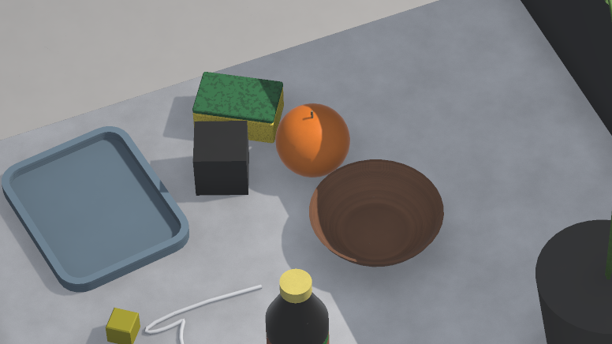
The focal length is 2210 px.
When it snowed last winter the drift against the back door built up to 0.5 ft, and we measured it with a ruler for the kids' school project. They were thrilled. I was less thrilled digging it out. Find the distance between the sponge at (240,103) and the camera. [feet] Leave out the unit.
7.8
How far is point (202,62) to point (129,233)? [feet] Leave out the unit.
3.7
